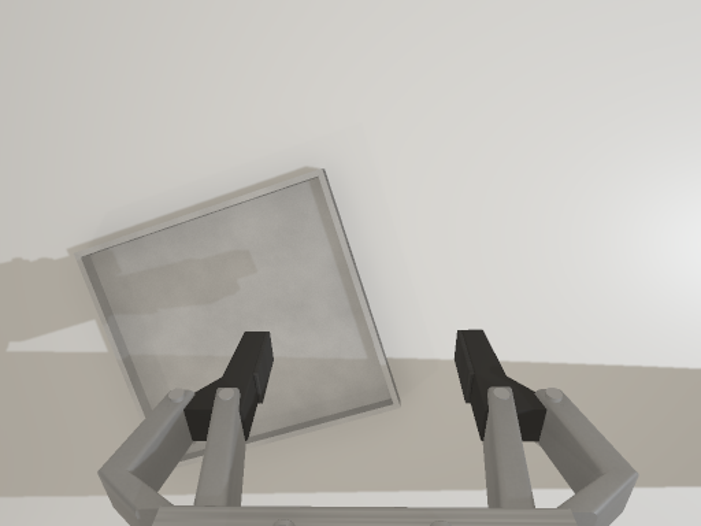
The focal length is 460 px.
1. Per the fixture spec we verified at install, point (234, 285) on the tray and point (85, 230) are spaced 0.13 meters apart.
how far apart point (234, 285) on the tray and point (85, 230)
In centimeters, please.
13 cm
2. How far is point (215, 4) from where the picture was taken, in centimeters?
33.4 cm
